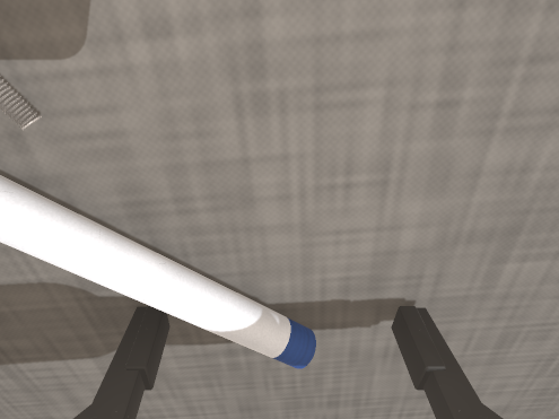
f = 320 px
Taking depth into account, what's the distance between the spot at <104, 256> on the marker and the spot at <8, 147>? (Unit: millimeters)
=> 41
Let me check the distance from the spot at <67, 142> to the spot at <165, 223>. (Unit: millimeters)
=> 37
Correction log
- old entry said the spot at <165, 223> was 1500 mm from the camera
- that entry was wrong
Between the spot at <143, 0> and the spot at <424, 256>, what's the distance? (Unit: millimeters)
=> 119
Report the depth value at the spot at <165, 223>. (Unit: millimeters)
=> 105
